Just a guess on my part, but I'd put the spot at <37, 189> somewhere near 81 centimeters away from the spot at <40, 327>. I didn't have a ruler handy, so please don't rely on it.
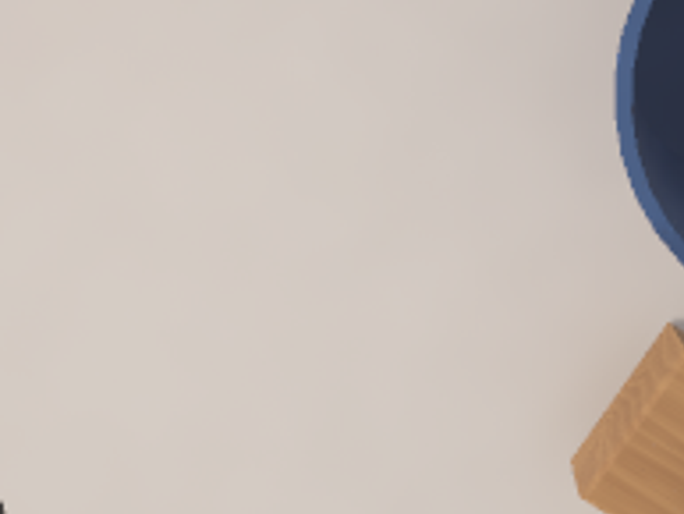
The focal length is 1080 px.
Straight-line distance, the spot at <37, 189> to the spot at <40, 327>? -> 3.8 centimeters
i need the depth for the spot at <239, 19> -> 27.9 centimeters
